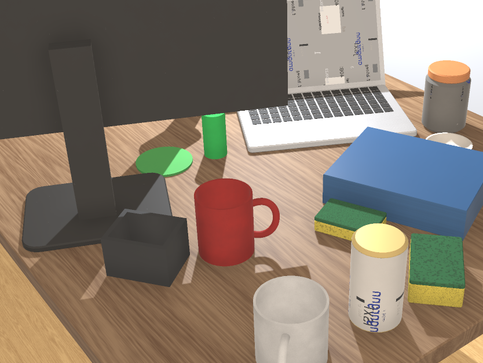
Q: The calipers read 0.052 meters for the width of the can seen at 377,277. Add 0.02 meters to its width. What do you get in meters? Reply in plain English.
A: That would be 0.072 meters.
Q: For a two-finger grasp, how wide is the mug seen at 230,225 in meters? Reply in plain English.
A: 0.093 meters
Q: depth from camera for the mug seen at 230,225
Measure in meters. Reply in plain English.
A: 0.82 meters.
